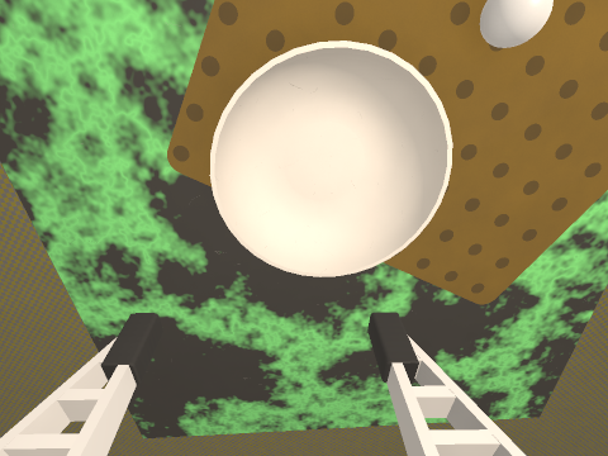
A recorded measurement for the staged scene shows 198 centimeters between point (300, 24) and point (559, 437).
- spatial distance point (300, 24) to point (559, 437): 198 centimeters
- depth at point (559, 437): 141.9 centimeters
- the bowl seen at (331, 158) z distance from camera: 18.6 centimeters
